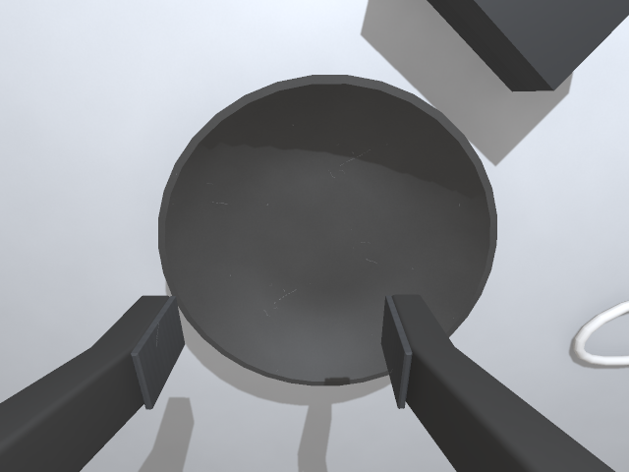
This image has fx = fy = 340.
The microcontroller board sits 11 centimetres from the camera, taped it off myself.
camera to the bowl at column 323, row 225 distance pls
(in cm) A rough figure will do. It's about 17 centimetres away.
